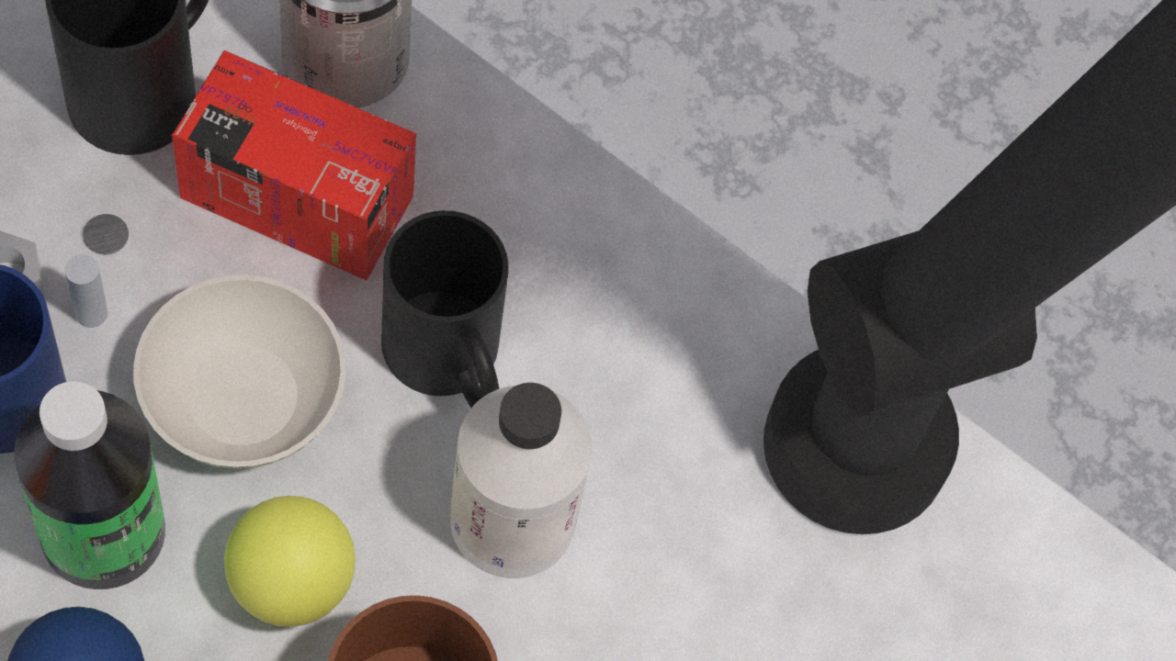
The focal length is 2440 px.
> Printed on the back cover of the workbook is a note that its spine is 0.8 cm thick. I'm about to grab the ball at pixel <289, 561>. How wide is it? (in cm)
I'd put it at 6.6 cm.
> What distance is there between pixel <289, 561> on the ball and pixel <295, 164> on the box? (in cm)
Around 22.3 cm.
